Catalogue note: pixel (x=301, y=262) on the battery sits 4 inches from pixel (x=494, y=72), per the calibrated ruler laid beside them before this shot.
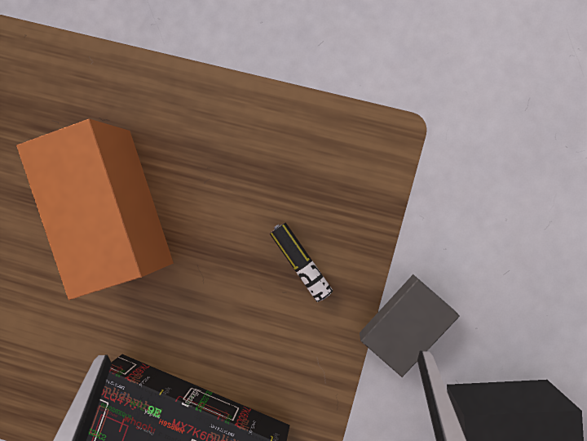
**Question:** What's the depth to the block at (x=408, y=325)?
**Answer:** 7 inches

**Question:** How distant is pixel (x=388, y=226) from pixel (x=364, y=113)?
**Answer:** 2 inches

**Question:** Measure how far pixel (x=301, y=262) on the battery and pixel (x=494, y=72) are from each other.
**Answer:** 4 inches

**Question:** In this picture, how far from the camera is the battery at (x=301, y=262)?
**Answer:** 7 inches

